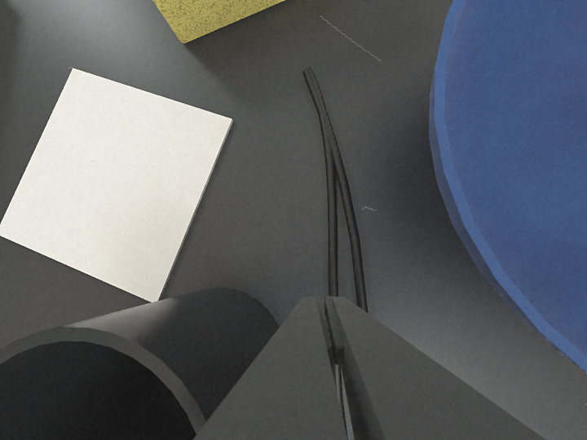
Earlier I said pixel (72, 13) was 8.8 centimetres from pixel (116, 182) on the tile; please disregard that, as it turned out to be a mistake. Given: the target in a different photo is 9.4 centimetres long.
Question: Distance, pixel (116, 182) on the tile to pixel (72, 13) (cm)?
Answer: 12.1 centimetres

